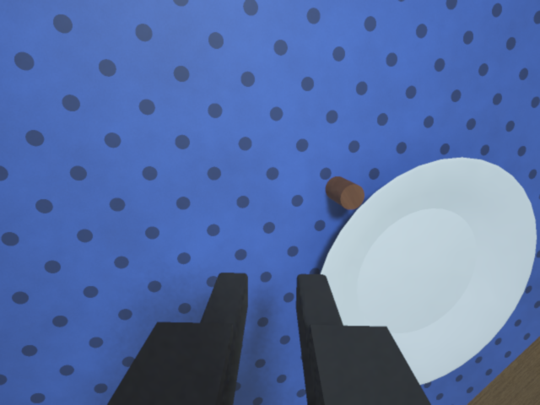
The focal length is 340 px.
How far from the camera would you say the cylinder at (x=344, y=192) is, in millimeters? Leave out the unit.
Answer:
233
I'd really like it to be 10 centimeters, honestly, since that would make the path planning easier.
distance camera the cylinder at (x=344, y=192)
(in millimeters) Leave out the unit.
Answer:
233
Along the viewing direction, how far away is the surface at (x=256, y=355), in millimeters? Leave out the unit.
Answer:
286
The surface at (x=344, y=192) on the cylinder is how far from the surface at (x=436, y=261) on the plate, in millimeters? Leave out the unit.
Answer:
135
